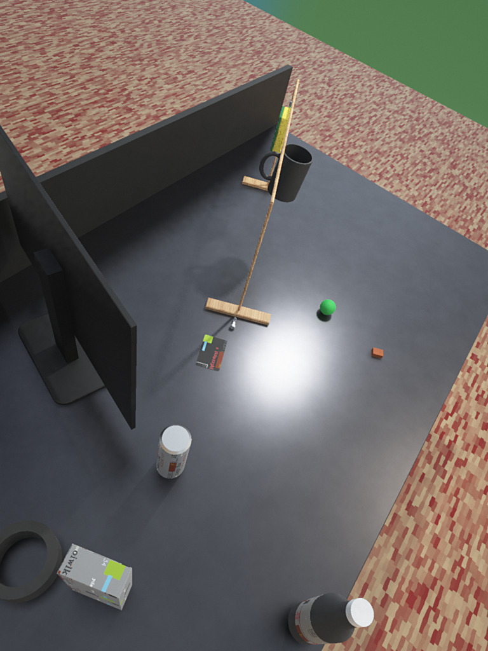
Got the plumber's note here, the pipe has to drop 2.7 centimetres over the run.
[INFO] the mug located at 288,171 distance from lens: 99.7 centimetres
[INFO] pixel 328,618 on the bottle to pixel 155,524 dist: 32.6 centimetres
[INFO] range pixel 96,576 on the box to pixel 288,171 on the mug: 84.1 centimetres
